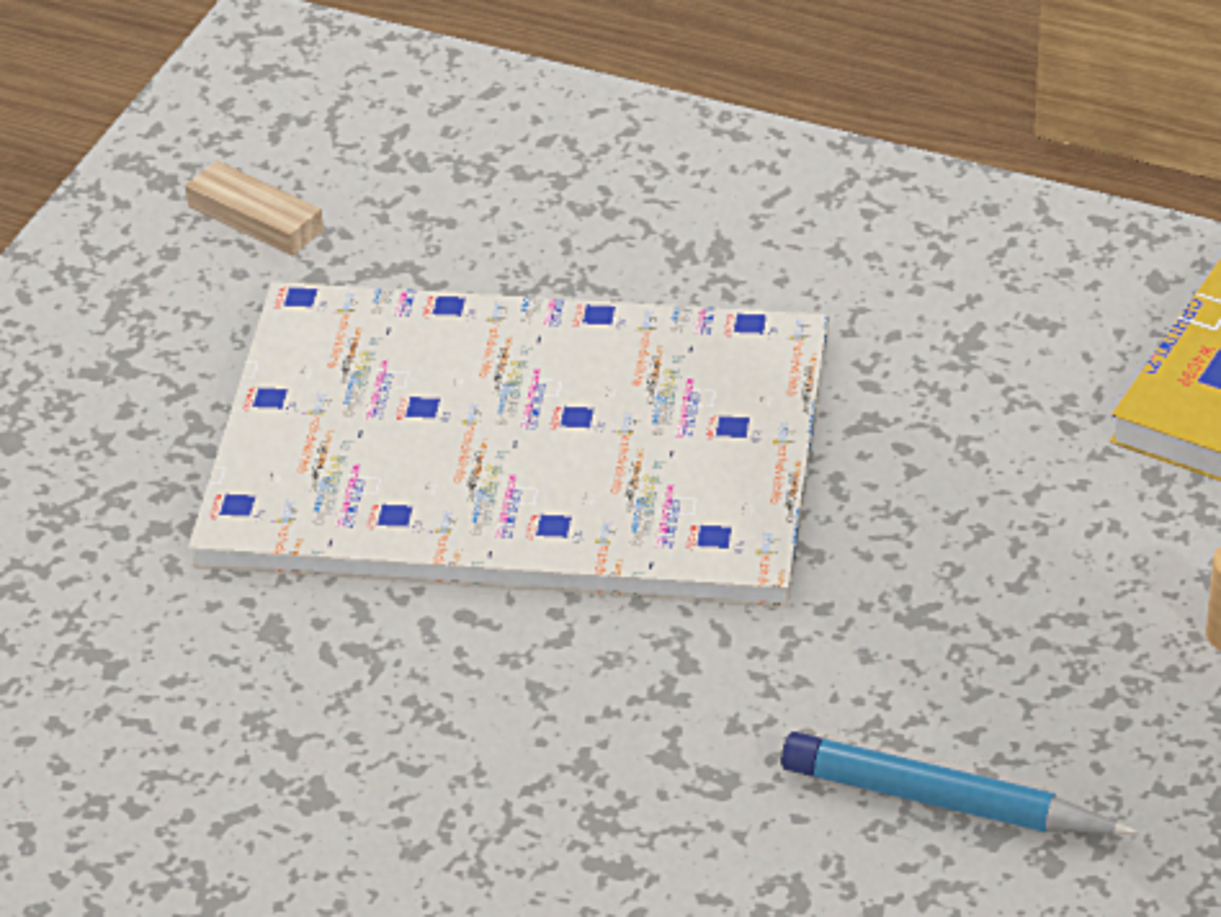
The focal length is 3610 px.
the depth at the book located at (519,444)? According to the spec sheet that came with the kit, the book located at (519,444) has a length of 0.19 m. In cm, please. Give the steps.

Actual size ~ 19.0 cm (as stated)
Endpoints: (228, 422), (806, 461)
Size in the image = sqrt((806 - 228)**2 + (461 - 422)**2) = 579 px
Distance from the camera = focal length * actual size / size in the image = 3610 * 19.0 / 579 = 118.5 cm
